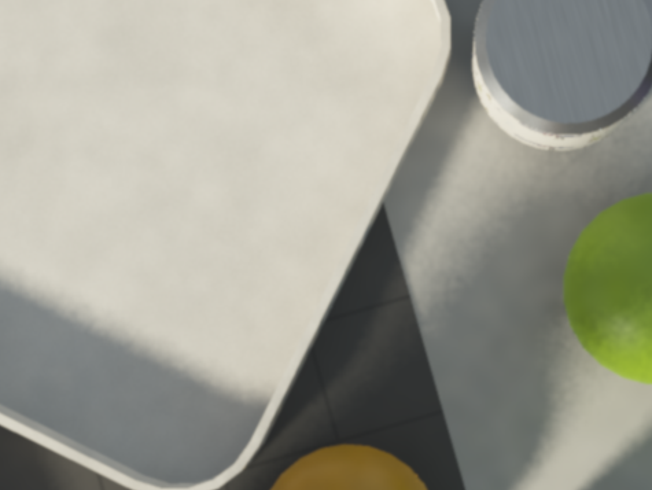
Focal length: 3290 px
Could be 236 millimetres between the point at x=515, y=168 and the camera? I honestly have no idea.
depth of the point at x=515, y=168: 1258 millimetres
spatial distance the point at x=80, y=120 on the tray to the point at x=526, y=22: 207 millimetres
